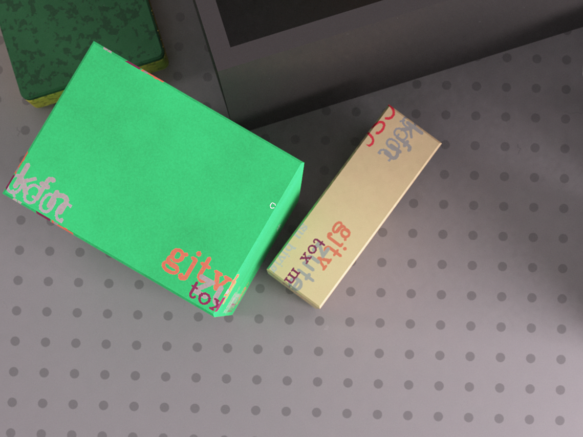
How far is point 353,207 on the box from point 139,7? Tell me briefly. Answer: Close to 14.3cm.
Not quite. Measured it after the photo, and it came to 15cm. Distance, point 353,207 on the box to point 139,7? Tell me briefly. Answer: 15cm
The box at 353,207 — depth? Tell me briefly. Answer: Depth: 58.6cm.
